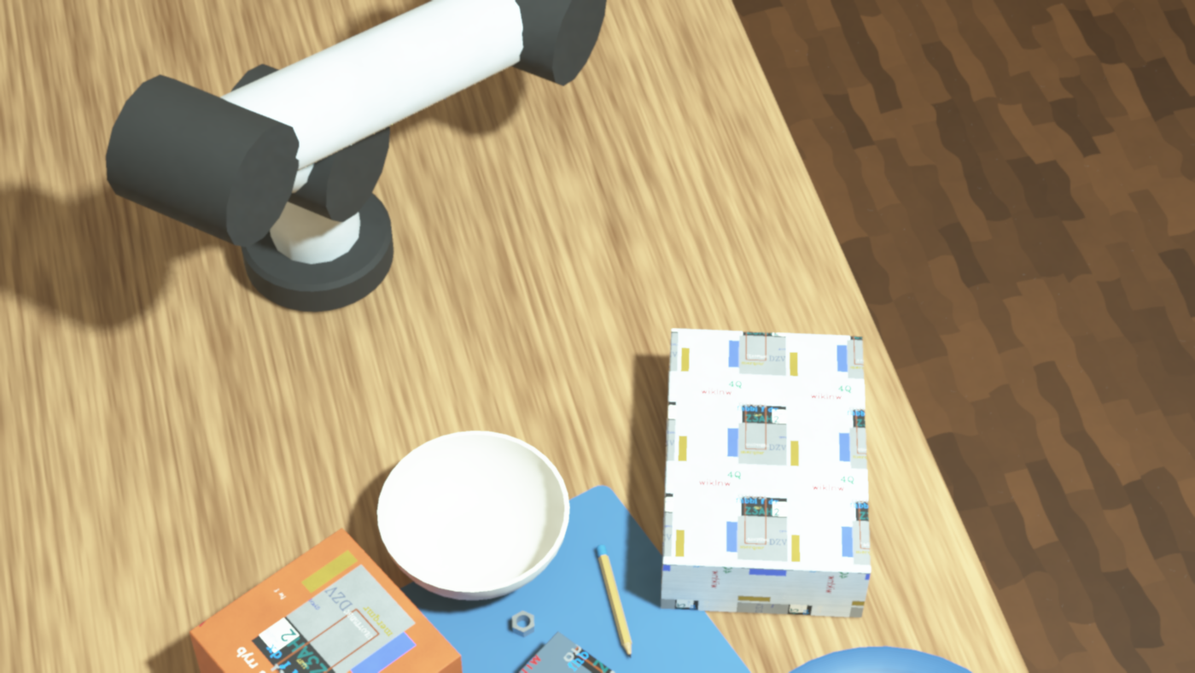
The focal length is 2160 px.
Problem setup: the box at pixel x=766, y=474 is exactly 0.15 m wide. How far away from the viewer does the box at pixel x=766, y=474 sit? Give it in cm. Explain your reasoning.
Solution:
Actual span: about 15.0 cm, as given
Opposite edges: (666, 469), (866, 476)
Span in the image = sqrt((866 - 666)^2 + (476 - 469)^2) = 200 px
Depth = focal length * actual span / span in the image = 2160 * 15.0 / 200 = 162.0 cm
